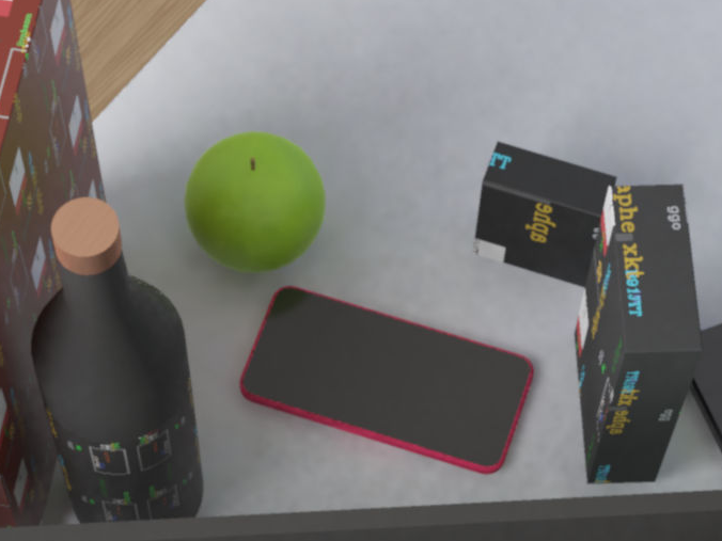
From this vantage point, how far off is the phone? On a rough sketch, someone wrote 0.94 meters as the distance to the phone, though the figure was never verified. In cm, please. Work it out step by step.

Physical span ≈ 15.8 cm
Edges: (256, 337), (518, 419)
Apparent span = sqrt((518 - 256)^2 + (419 - 337)^2) = 275 px
Focal length ≈ 2200 px
Distance = focal length * physical span / apparent span = 2200 * 15.8 / 275 = 126.4 cm
